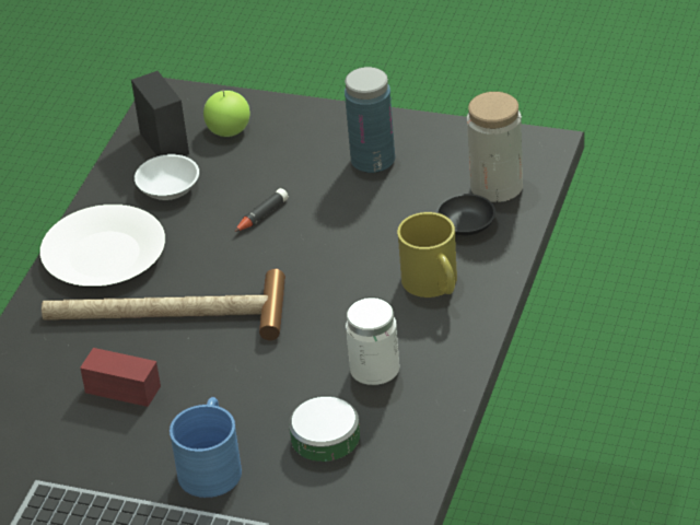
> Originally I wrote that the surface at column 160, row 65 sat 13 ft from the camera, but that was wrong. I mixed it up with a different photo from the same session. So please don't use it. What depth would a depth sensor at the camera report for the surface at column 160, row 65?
About 15.2 ft.
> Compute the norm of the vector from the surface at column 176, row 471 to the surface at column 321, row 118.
My estimate is 2.3 ft.
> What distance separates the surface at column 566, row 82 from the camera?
I'd say 14.7 ft.
